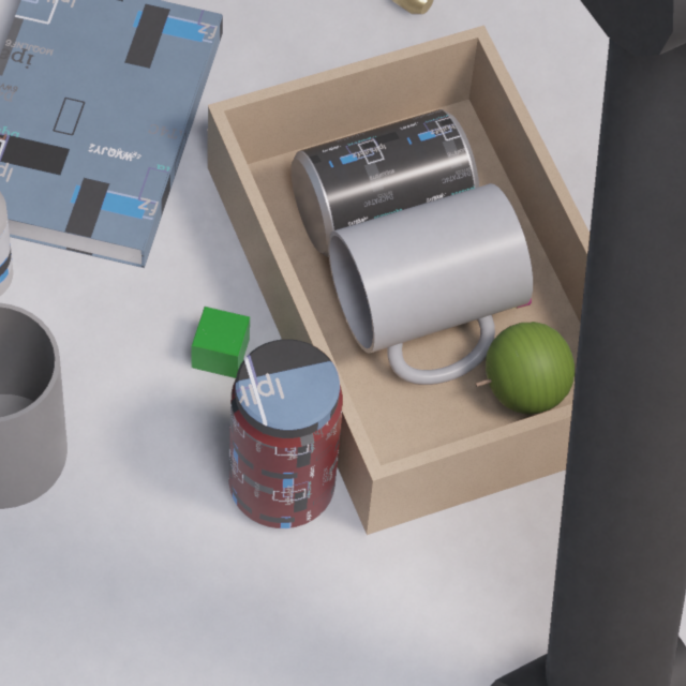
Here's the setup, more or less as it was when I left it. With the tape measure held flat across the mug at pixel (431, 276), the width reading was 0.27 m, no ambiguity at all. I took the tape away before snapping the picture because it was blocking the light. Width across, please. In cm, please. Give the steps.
Physical size = 27.0 cm (from the question)
So the width is 27.0 cm.
